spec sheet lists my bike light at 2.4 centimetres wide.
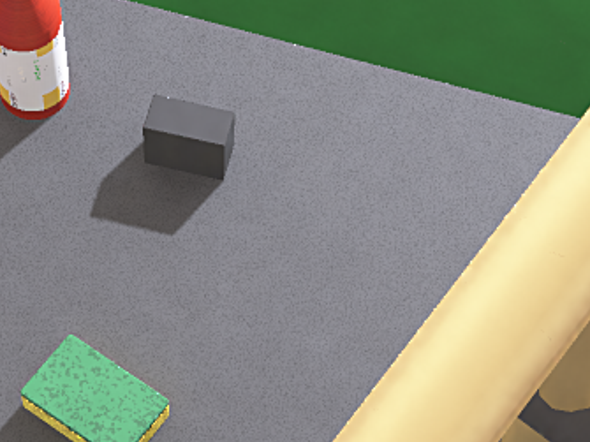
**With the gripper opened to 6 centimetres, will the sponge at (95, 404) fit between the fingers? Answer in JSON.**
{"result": false}

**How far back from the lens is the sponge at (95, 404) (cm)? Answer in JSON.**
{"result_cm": 138}

